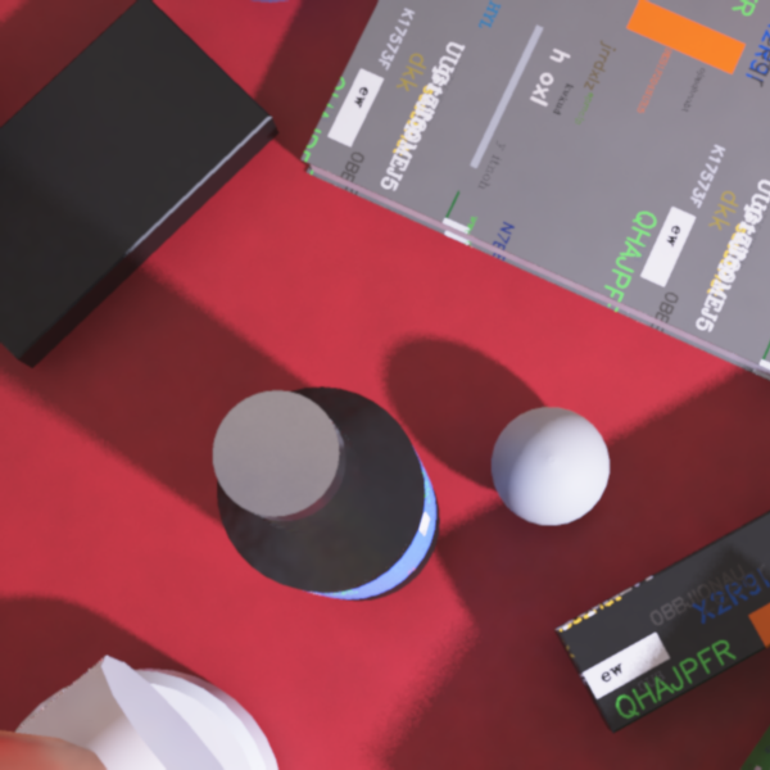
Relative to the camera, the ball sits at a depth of 0.584m.
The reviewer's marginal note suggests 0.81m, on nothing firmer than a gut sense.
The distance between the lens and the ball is 0.584m.
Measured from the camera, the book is 0.626m away.
